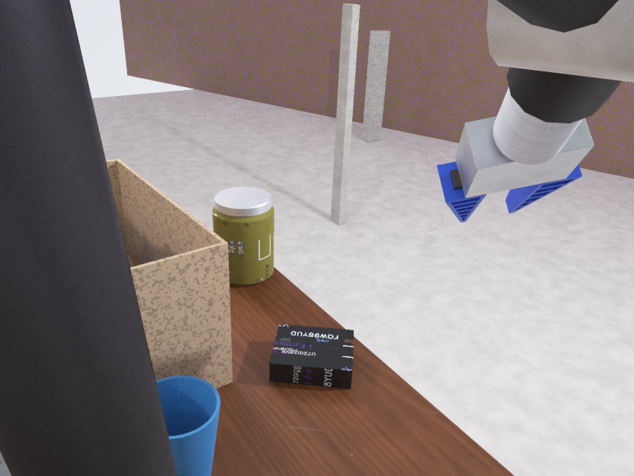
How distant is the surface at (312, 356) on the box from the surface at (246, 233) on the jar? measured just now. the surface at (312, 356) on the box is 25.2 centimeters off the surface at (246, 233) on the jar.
25.2 centimeters
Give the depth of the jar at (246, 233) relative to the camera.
88.7 centimeters
